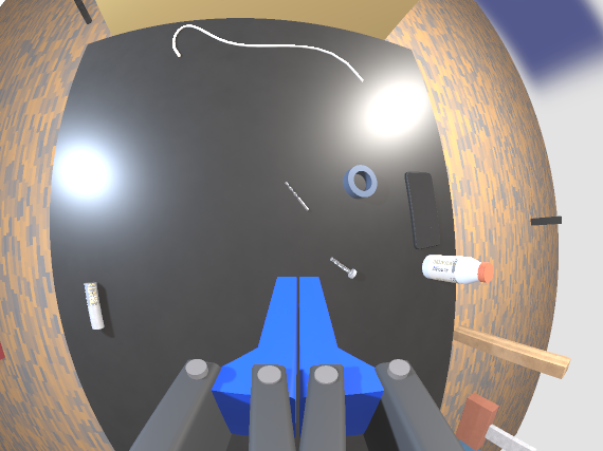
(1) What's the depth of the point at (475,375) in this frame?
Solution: 1.558 metres from the camera.
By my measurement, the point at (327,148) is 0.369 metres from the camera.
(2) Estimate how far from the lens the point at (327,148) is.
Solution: 0.369 metres, as you mentioned.
